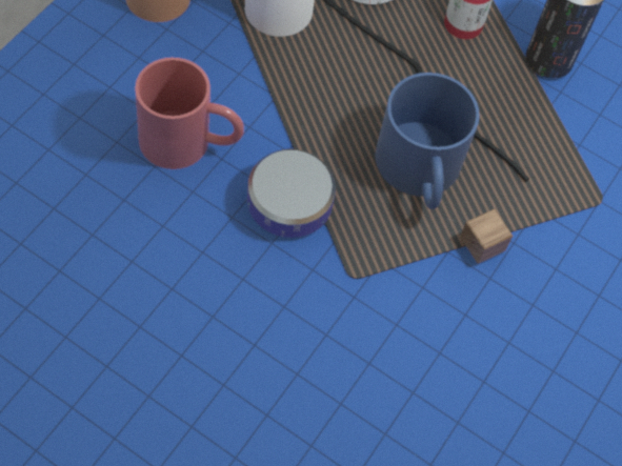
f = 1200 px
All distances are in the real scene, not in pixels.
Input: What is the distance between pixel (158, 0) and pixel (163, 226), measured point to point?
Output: Close to 25.3 cm.
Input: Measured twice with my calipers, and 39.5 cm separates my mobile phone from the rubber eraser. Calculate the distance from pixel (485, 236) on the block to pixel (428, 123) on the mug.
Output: Straight line: 15.3 cm.
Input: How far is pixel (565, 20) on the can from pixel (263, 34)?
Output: Estimated: 31.9 cm.
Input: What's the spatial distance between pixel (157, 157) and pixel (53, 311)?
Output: Roughly 18.4 cm in a straight line.
